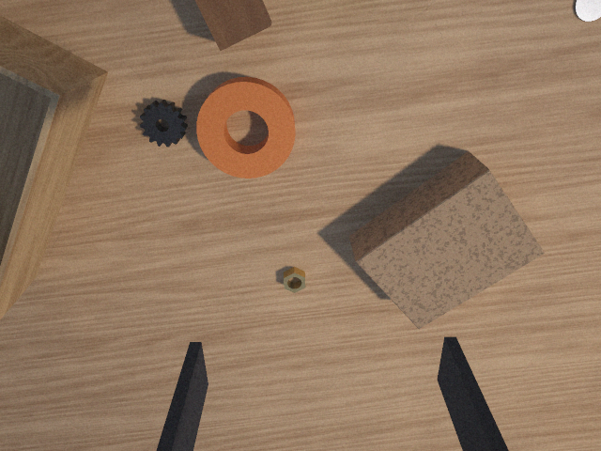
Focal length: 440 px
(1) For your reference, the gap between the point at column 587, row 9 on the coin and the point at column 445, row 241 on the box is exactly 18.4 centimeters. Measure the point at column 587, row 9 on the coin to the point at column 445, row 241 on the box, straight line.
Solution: 18.4 centimeters.
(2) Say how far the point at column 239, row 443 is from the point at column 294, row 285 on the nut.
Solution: 23.6 centimeters.
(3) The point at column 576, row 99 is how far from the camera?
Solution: 32.9 centimeters.
